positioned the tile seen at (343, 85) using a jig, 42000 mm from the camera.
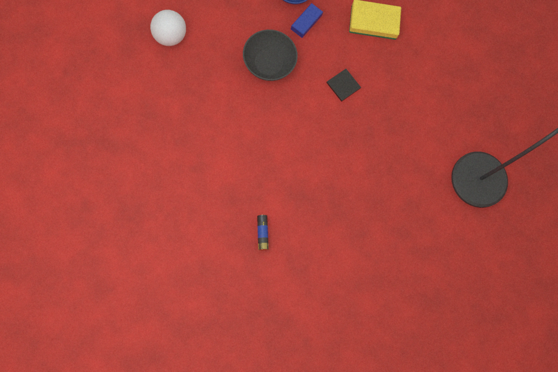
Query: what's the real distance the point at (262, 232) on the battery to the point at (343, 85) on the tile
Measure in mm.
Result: The distance is about 376 mm.
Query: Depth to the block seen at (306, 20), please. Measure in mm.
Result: Looks like 1306 mm.
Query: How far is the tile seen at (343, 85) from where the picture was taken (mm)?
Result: 42000 mm can't be right. It looks like about 1294 mm.
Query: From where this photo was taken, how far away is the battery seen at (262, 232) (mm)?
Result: It's roughly 1189 mm from the lens.
